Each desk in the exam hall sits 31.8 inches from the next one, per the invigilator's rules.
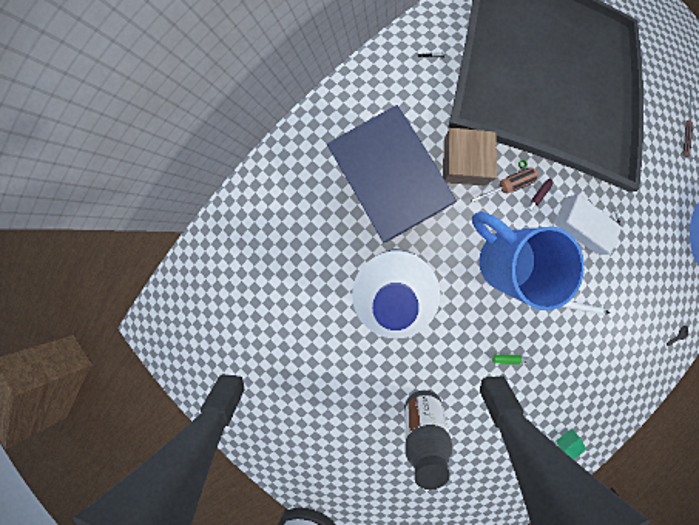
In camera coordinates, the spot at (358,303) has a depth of 10.1 inches.
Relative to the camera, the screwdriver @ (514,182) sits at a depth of 12.8 inches.
